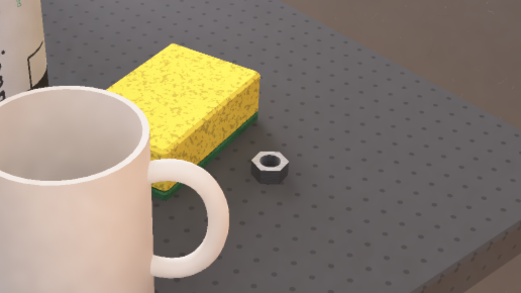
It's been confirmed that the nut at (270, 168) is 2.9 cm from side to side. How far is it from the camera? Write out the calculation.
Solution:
Physical size: about 2.9 cm, as given
Edge pixels: (251, 168), (288, 168)
Size in pixels = 288 - 251 = 37 px
Focal length: about 940 px
Depth = focal length * physical size / size in pixels = 940 * 2.9 / 37 = 73.7 cm
